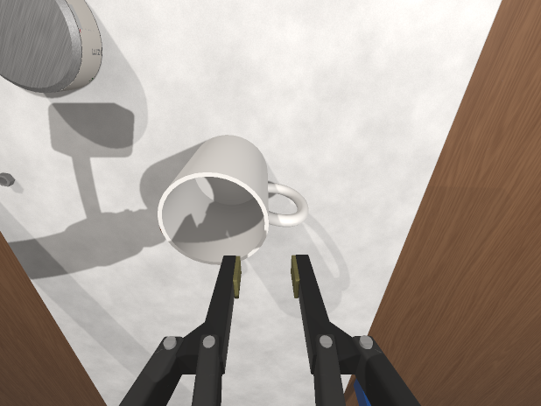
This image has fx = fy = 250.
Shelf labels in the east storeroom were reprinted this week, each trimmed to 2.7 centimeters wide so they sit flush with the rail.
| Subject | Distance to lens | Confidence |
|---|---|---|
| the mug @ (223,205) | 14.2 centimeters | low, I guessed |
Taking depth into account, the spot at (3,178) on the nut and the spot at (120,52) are 20 centimeters apart.
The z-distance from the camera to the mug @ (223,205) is 27.2 centimeters.
